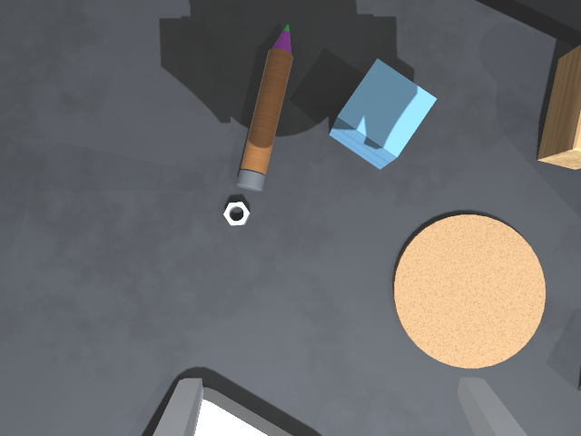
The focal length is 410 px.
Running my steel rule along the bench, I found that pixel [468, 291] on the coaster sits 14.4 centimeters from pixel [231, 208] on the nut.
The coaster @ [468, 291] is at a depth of 23.3 centimeters.
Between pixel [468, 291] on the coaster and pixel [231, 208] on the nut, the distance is 14.4 centimeters.
